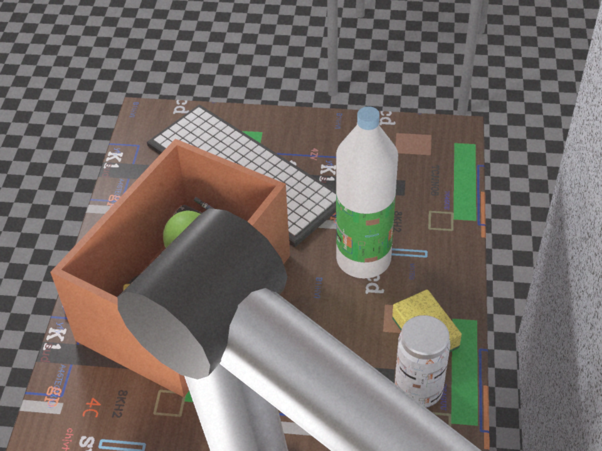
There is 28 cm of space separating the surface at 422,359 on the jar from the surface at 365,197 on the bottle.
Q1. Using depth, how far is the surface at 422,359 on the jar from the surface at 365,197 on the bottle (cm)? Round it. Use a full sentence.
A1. The vector from the surface at 422,359 on the jar to the surface at 365,197 on the bottle has a length of 28 cm.

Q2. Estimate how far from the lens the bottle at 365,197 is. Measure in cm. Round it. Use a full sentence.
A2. The range from the camera to the bottle at 365,197 is 155 cm.

